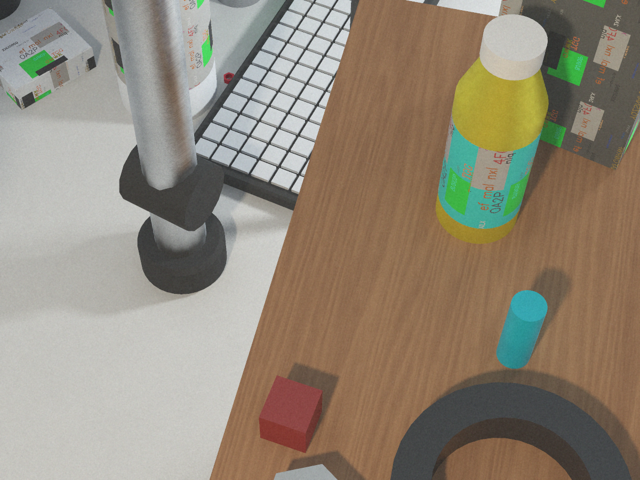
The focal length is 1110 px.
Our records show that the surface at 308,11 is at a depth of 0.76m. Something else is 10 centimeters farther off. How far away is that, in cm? 86 centimeters.
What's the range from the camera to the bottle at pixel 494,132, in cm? About 39 centimeters.
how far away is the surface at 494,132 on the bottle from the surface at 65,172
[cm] About 37.4 centimeters.
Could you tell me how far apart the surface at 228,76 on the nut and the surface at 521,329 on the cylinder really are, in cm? About 39.5 centimeters.
